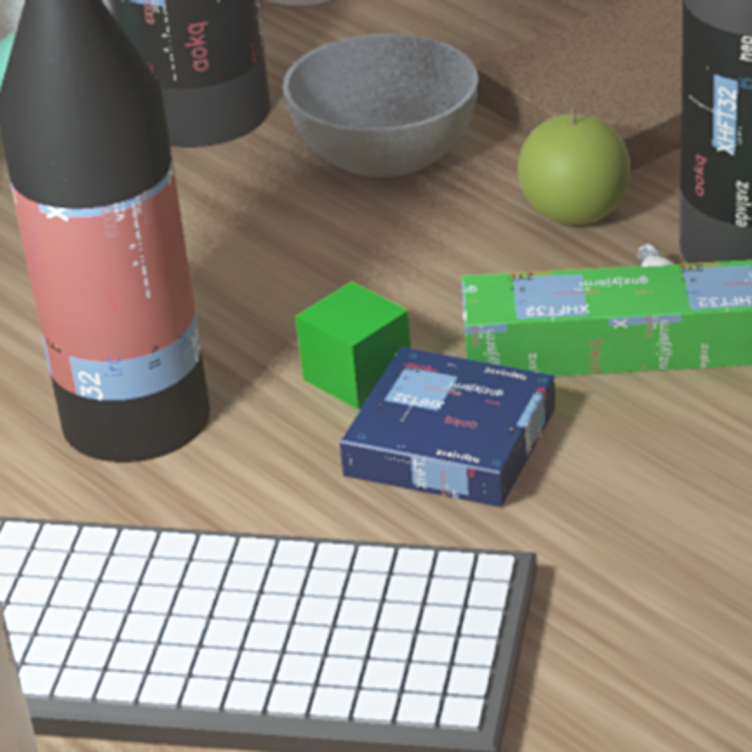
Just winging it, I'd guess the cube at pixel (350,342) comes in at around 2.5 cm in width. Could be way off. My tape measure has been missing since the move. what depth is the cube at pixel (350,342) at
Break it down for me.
Real size: about 5.2 cm
Opposite edges: (299, 314), (389, 363)
Size in the image = sqrt((389 - 299)^2 + (363 - 314)^2) = 102 px
Focal length: about 2280 px
Distance from the camera = focal length * real size / size in the image = 2280 * 5.2 / 102 = 116.2 cm
